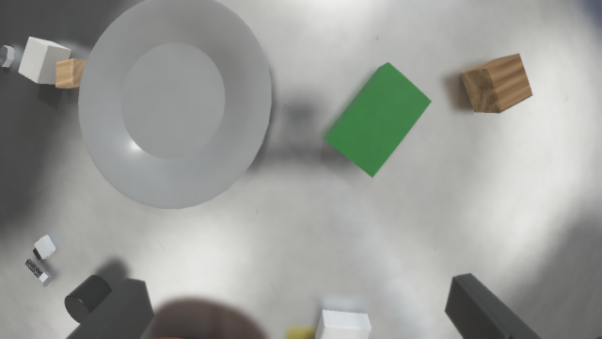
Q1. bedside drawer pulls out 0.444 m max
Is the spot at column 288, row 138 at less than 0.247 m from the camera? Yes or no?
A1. Yes

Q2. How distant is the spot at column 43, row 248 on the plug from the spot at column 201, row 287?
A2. 0.173 m

